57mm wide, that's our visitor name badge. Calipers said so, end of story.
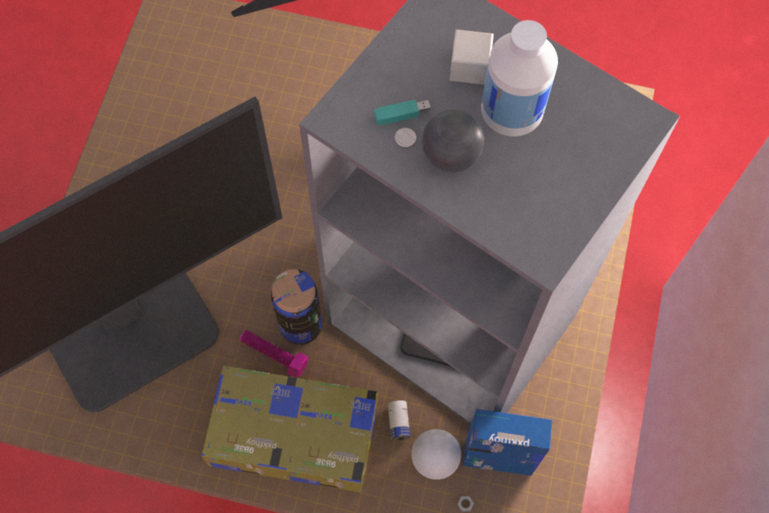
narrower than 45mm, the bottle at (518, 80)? nope
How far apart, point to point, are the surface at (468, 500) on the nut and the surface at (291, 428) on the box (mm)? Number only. 260
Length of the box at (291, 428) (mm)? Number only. 215
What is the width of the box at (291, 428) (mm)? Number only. 135
